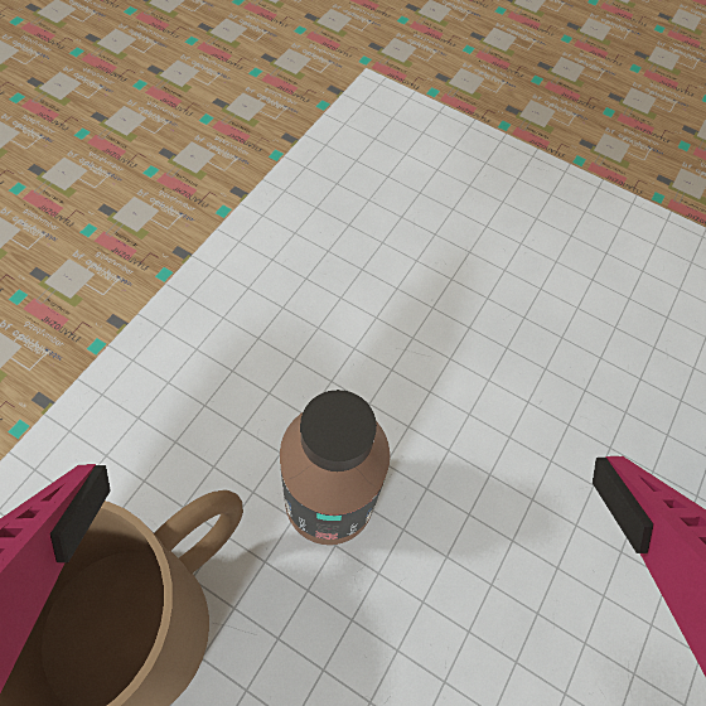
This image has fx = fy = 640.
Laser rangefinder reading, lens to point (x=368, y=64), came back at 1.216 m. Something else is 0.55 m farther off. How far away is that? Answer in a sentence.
Going by the figure you gave, it's 1.766 m.
